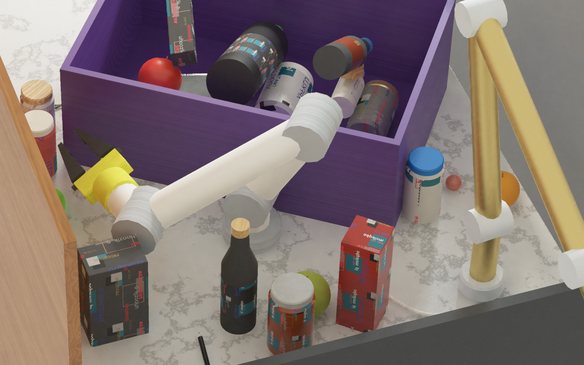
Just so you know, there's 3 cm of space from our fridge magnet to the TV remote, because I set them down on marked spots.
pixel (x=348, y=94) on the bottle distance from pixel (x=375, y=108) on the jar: 6 cm
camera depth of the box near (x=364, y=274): 398 cm
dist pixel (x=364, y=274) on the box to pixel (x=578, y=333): 38 cm
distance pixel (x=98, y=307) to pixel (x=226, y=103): 43 cm
